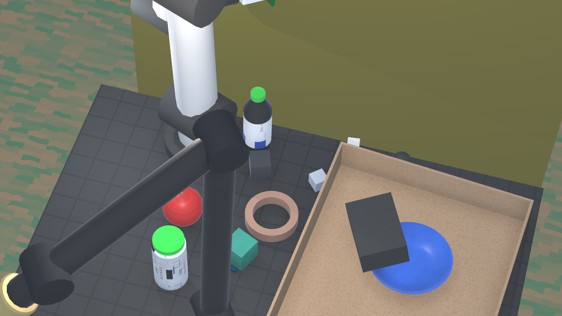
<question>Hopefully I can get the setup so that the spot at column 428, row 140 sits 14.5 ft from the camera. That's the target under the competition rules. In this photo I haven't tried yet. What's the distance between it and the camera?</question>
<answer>Depth: 10.6 ft.</answer>
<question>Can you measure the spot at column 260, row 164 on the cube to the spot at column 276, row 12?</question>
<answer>Around 1.2 ft.</answer>
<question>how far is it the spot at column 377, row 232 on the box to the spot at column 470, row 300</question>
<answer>roughly 0.7 ft</answer>
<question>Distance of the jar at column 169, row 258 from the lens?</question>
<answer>I'd estimate 8.6 ft.</answer>
